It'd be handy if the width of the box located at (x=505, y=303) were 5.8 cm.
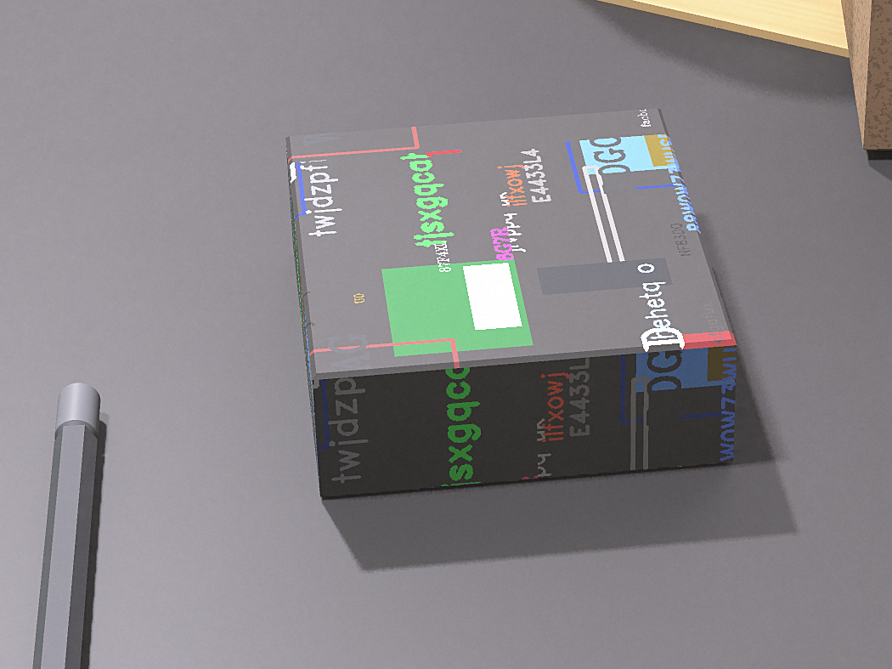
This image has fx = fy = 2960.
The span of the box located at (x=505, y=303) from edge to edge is 7.5 cm.
